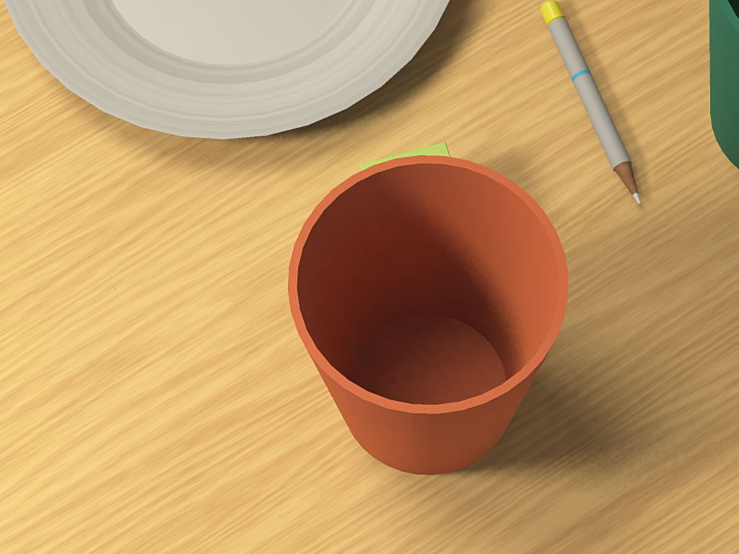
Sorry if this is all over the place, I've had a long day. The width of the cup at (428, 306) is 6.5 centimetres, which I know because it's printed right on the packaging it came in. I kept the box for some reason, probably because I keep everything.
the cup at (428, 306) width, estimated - 6.5 centimetres
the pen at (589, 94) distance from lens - 63.9 centimetres
